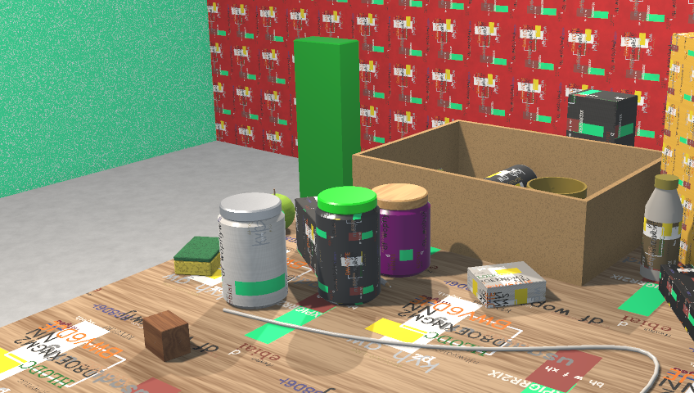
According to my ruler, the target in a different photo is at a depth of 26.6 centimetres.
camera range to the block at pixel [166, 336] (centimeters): 101.6
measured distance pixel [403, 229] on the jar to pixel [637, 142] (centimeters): 253.9
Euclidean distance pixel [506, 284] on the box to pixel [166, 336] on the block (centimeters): 42.9
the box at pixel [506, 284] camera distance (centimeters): 113.8
